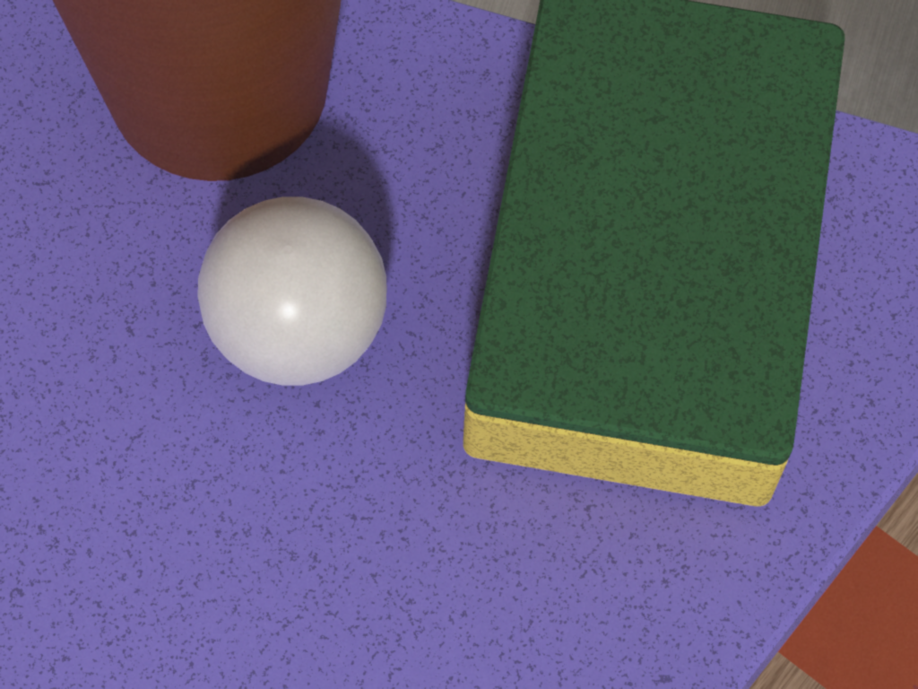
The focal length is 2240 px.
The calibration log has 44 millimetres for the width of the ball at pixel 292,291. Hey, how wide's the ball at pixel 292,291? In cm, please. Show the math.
Physical size = 4.4 cm (as stated)
There's nothing to calculate: the width is 4.4 cm.
